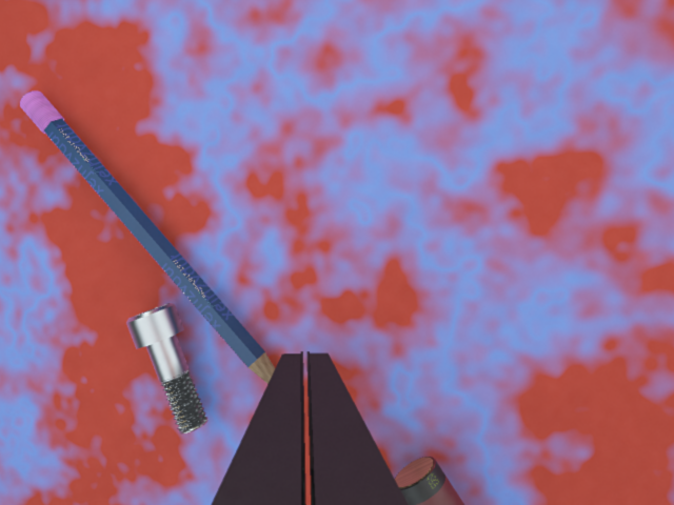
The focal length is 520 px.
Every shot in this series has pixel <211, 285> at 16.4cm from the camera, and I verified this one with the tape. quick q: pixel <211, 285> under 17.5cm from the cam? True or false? True.
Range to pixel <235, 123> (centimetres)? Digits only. 15.6
